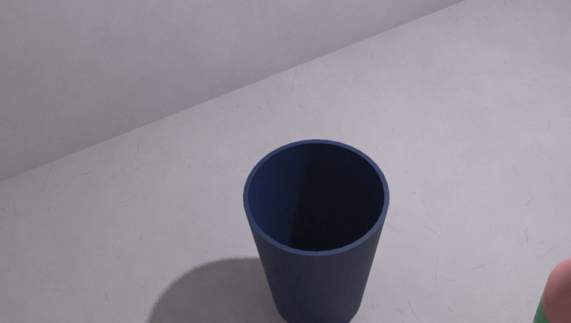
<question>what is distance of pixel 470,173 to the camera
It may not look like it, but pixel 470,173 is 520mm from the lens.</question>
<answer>520mm</answer>
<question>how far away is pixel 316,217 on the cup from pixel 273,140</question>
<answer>93mm</answer>
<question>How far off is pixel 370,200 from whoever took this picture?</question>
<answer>429mm</answer>
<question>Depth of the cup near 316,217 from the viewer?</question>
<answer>462mm</answer>
